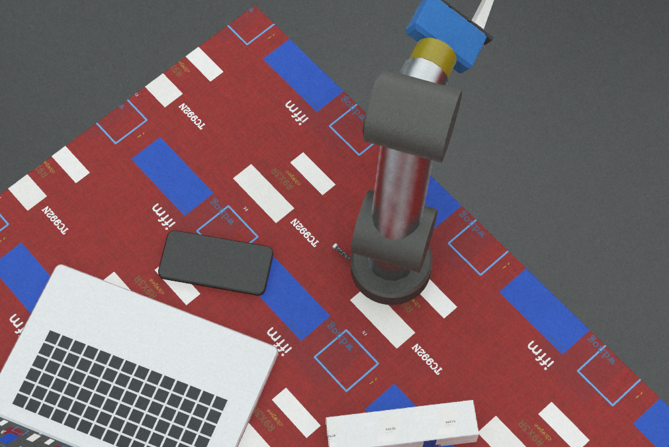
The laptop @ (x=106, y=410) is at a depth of 1.72 m.
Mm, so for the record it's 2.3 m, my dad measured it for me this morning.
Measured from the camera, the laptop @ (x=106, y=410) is 2.3 m away.
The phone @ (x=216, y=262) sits 2.42 m from the camera.
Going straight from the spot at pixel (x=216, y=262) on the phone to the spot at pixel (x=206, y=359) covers 0.19 m.
